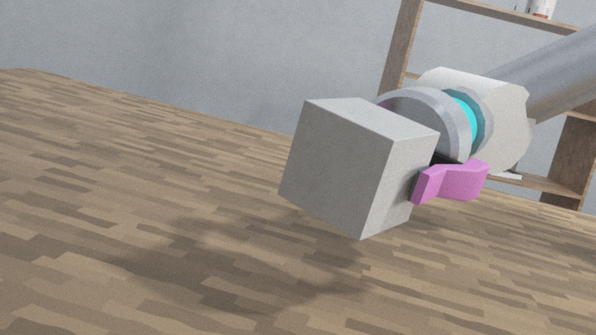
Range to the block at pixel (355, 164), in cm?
32.5

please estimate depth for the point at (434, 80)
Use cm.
58

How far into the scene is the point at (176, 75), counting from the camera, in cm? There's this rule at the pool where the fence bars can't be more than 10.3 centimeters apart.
384.8

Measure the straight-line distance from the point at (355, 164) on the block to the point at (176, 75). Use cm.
365.2

